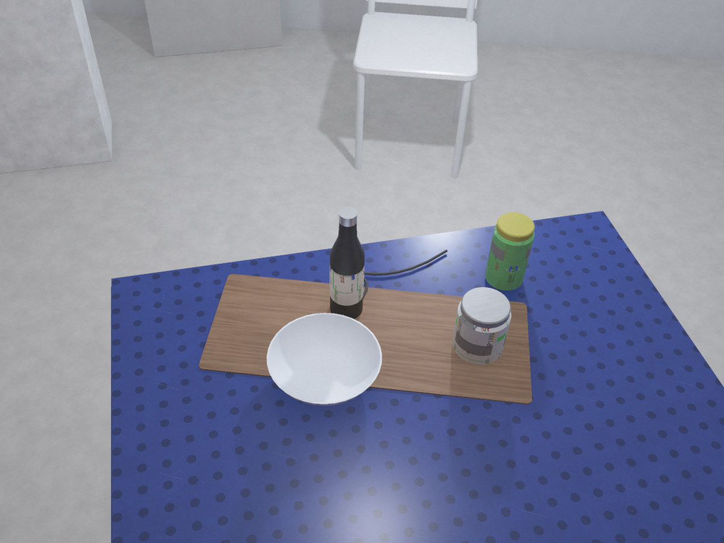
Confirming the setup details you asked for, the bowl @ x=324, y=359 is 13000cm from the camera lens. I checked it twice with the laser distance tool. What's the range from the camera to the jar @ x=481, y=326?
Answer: 124cm
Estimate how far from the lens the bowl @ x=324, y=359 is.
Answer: That 13000cm doesn't fit this picture. I'd estimate 131cm.
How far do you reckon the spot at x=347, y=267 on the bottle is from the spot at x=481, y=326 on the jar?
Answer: 24cm
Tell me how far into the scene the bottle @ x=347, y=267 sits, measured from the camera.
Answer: 128cm
